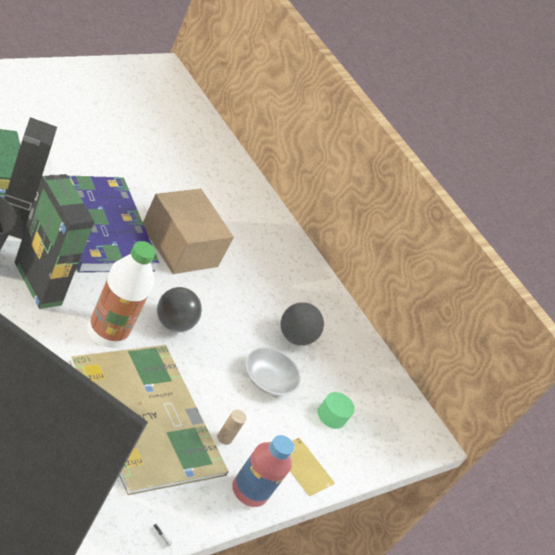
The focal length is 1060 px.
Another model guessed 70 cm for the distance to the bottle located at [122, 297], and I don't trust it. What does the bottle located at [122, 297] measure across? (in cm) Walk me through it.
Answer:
Depth ~ 143.6 cm
Endpoints: (105, 285), (144, 303)
Size in pixels = sqrt((144 - 105)**2 + (303 - 285)**2) = 43 px
Actual size = depth * size in pixels / focal length = 143.6 * 43 / 1060 = 5.8 cm
